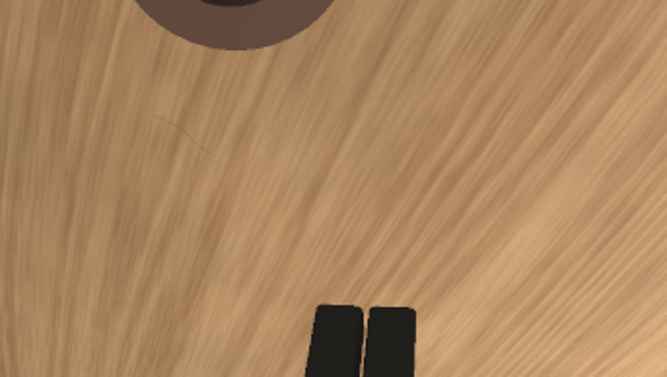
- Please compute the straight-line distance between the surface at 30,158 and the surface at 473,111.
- about 13.4 cm
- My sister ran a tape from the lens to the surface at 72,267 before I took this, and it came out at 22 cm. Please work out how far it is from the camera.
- 22 cm
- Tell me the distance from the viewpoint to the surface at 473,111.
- about 16.4 cm
